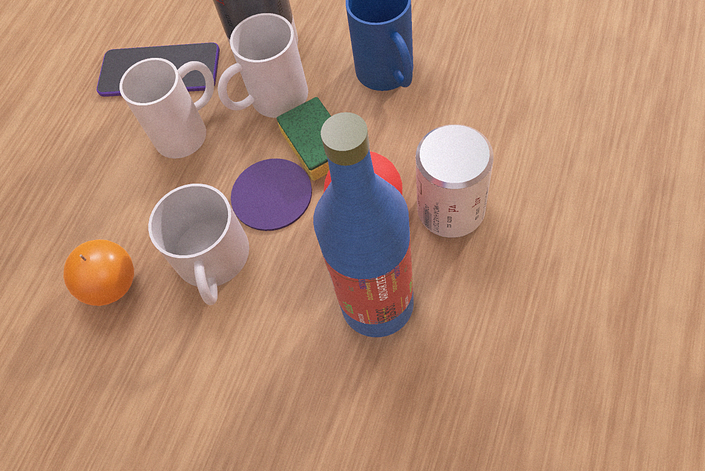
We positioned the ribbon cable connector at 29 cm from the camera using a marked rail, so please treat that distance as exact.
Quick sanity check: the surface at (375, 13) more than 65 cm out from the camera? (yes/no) Yes.
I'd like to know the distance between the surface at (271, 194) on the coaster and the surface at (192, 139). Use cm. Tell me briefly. About 12 cm.
